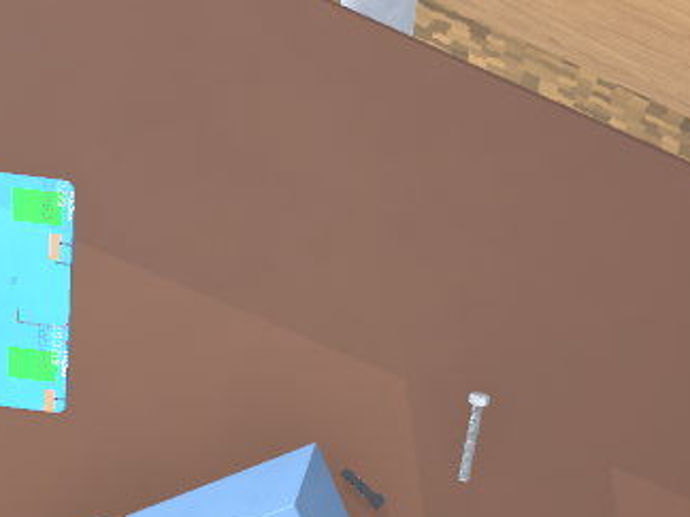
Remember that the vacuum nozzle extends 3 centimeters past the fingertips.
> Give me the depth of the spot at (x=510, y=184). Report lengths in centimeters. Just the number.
21
